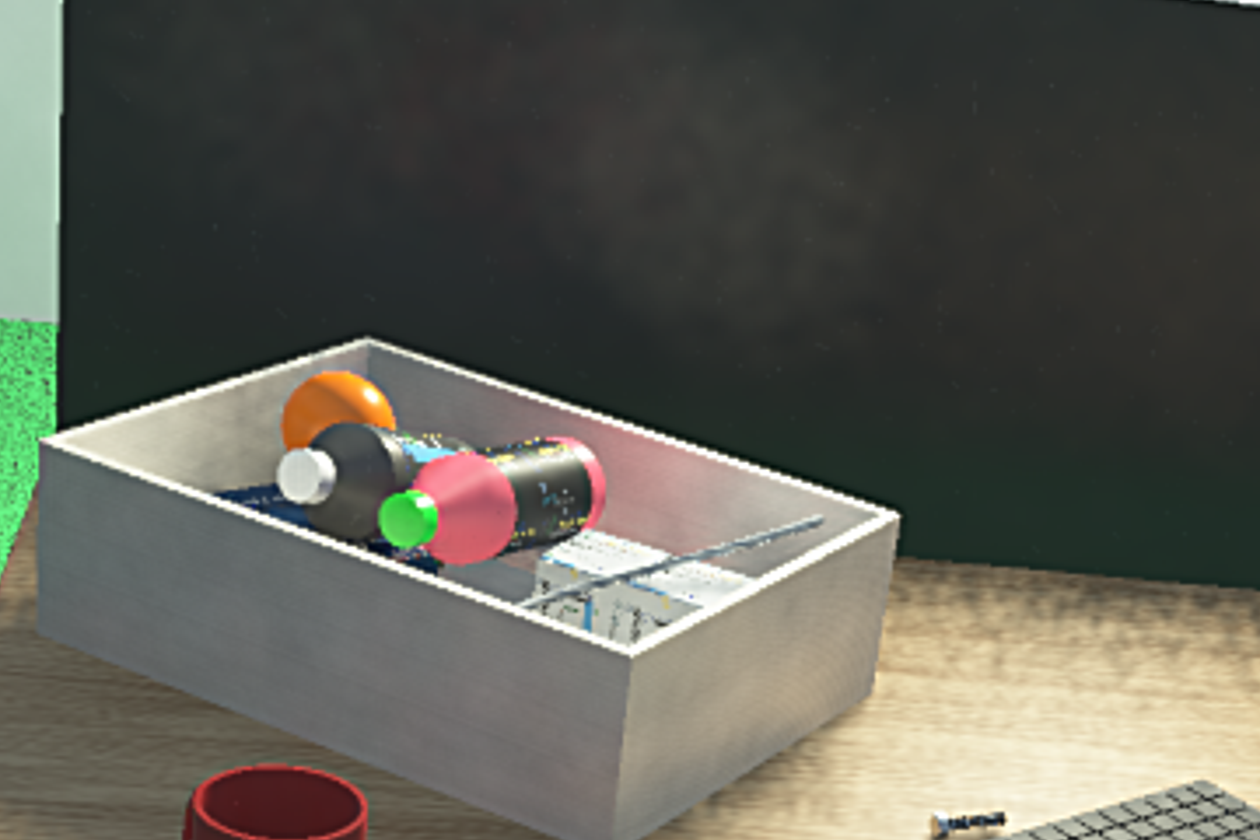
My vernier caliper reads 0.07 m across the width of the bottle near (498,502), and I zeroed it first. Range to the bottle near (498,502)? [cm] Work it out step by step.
True size ≈ 7.0 cm (your figure)
Edges: (481, 448), (503, 555)
Apparent size = √((503 - 481)² + (555 - 448)²) = 109 px
Focal length ≈ 2840 px
Depth = focal length · true size / apparent size = 2840 · 7.0 / 109 = 182.4 cm
